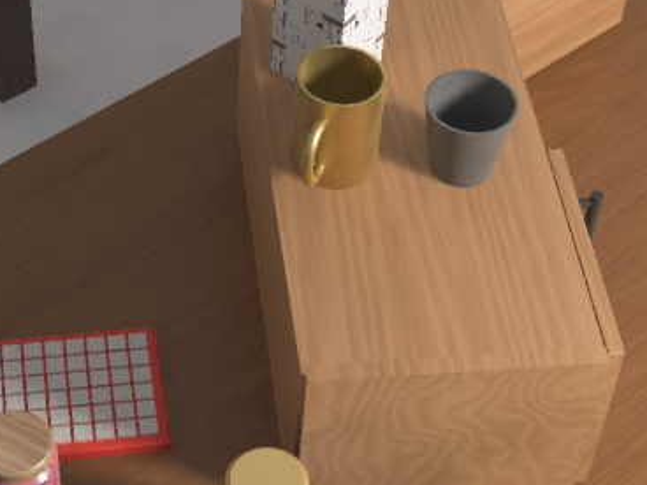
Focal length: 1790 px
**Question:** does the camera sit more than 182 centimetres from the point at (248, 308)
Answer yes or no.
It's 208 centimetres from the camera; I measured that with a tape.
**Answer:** yes

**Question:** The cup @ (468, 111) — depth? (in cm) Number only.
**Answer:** 193

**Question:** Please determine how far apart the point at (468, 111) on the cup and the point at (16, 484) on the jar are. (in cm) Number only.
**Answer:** 62

